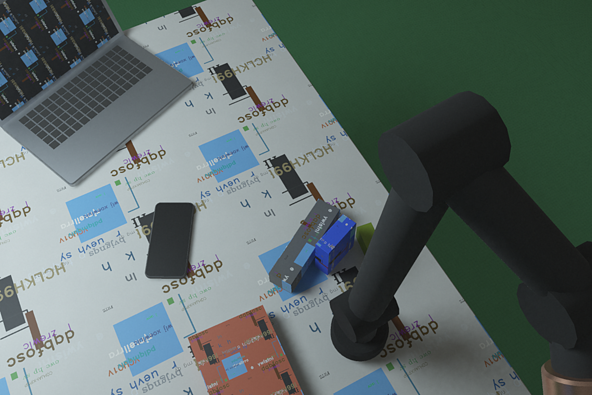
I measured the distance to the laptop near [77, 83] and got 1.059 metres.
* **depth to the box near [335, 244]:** 0.826 metres
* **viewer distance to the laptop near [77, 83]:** 1.059 metres
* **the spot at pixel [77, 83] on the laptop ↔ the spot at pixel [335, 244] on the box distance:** 0.55 metres
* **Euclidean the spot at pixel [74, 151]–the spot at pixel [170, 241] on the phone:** 0.234 metres
